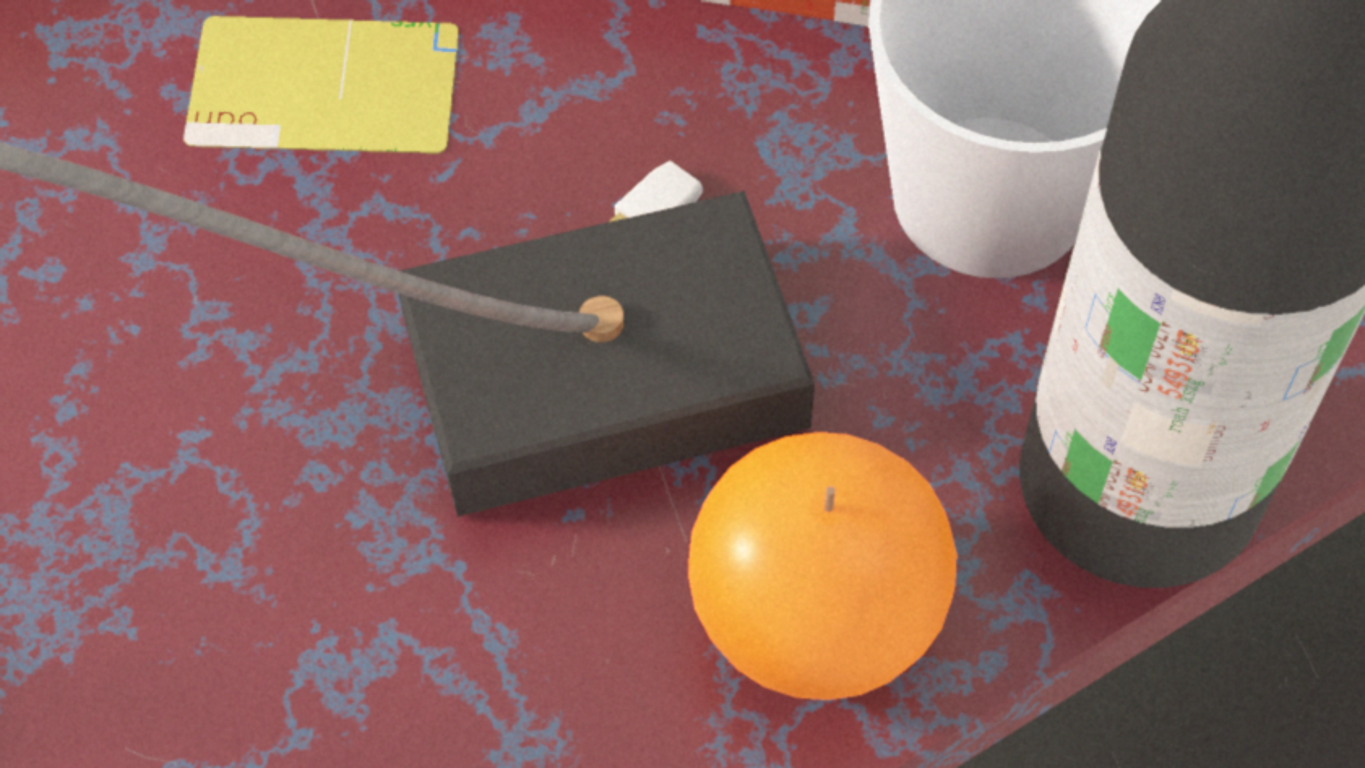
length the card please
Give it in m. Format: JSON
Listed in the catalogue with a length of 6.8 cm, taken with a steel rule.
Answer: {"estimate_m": 0.068}
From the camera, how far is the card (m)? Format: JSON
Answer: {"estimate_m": 0.574}
